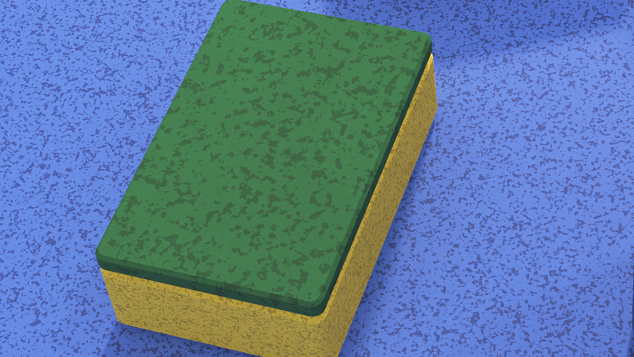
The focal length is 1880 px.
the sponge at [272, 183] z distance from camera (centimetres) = 48
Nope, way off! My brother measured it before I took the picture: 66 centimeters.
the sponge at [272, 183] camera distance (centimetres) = 66
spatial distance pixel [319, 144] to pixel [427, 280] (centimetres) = 6
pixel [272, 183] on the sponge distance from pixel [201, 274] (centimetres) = 4
